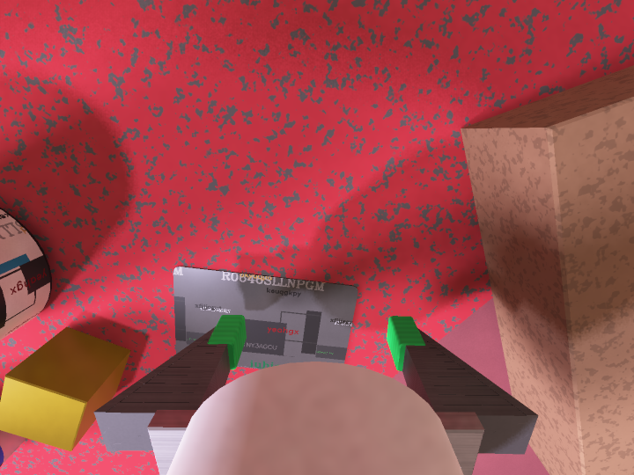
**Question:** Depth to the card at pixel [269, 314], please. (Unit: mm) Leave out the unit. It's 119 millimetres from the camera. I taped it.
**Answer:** 119

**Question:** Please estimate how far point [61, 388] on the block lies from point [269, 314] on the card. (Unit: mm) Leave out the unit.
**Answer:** 72

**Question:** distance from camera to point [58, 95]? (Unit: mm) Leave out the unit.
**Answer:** 93

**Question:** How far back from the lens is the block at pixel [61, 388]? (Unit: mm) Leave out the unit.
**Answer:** 101

